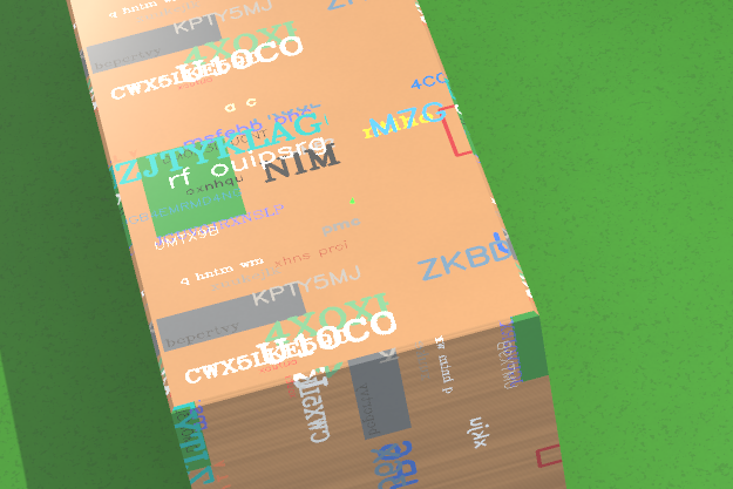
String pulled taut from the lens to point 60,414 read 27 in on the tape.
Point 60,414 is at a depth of 27 in.
